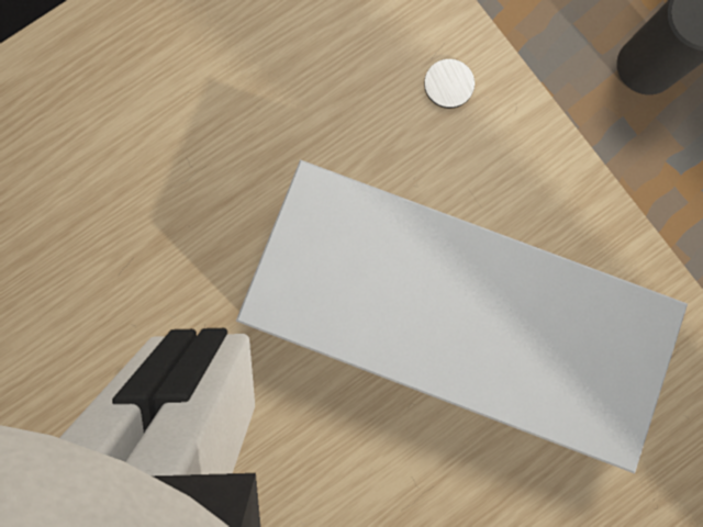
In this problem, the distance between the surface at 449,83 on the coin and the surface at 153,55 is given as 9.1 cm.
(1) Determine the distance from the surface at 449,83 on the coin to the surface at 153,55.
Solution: 9.1 cm
